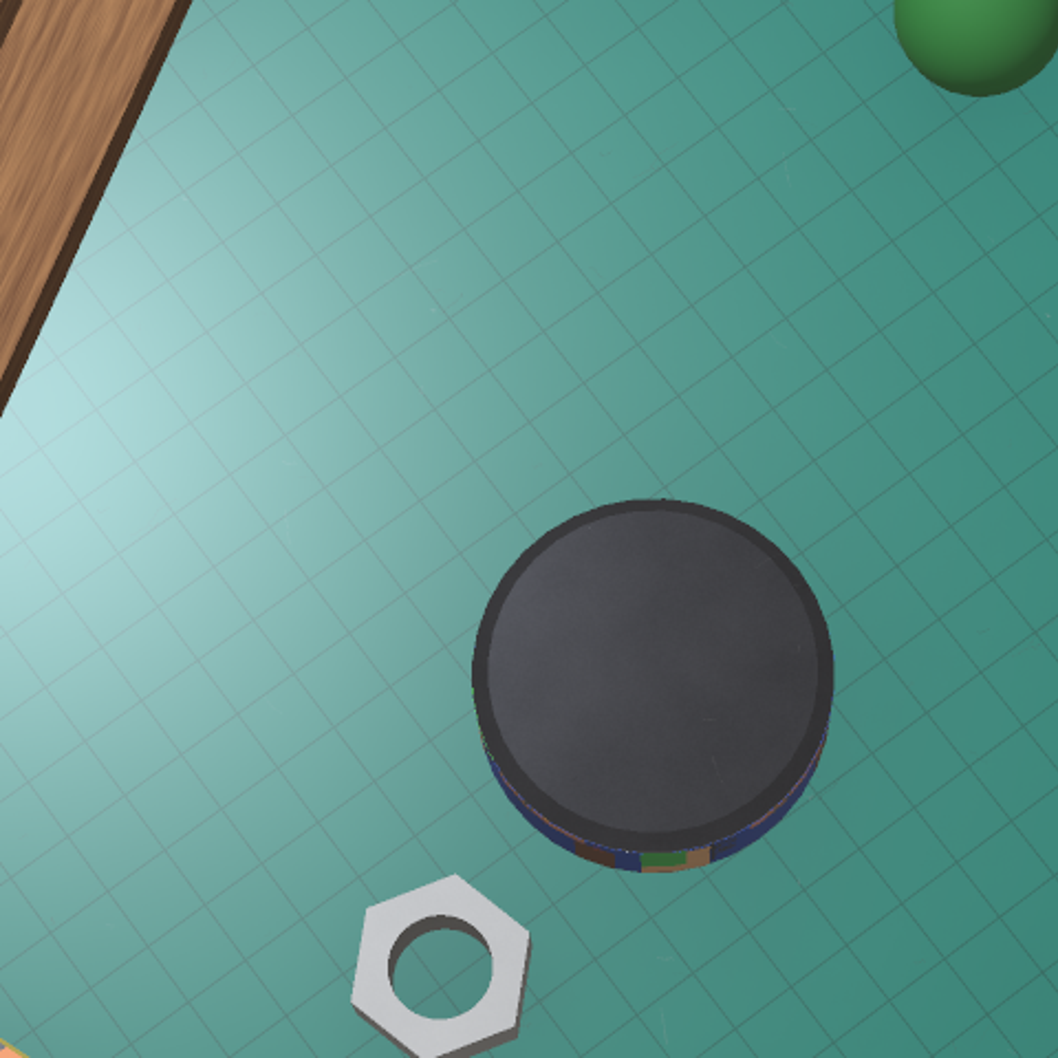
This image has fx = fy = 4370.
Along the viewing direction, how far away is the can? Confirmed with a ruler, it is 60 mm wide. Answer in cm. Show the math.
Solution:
Actual size = 6.0 cm (your figure)
Edges: (472, 685), (834, 685)
Size in pixels = 834 - 472 = 362 px
Distance from the camera = focal length * actual size / size in pixels = 4370 * 6.0 / 362 = 72.4 cm
